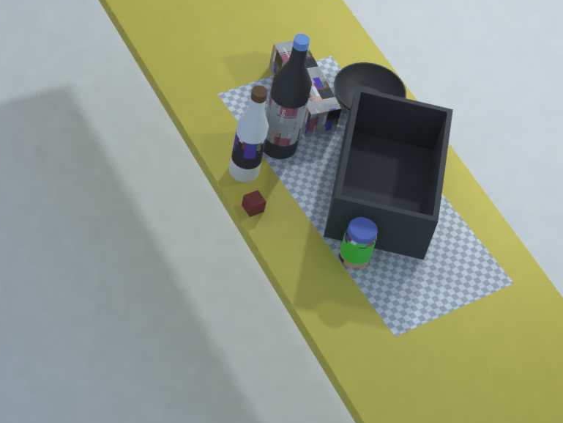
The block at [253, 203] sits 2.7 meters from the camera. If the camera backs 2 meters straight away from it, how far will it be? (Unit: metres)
4.7 meters
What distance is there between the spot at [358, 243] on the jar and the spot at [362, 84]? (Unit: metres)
About 0.49 meters
